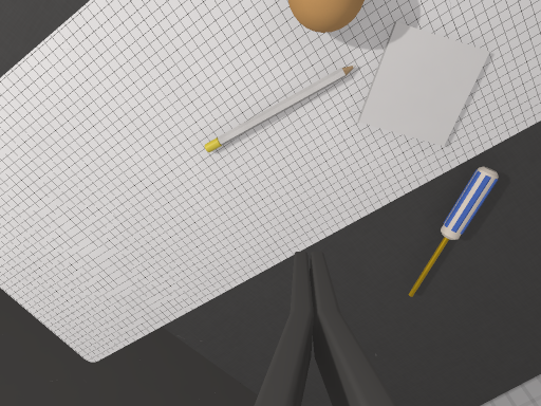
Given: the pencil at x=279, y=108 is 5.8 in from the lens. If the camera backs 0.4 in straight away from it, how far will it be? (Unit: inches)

6.2 in

